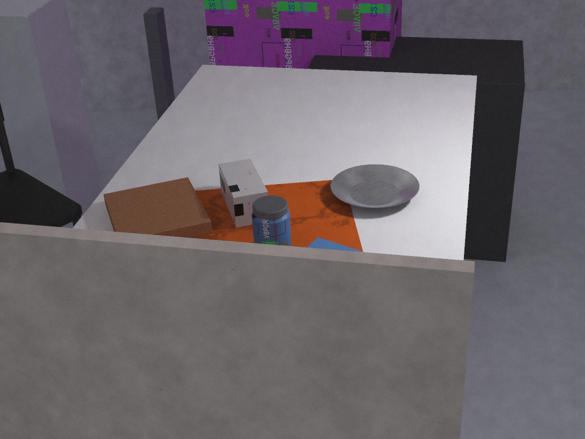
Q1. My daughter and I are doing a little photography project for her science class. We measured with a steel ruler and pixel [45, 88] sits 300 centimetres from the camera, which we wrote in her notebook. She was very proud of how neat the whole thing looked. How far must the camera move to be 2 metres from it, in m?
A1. 1 metre.

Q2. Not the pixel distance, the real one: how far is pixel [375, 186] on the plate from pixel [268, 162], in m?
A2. 0.25 metres.

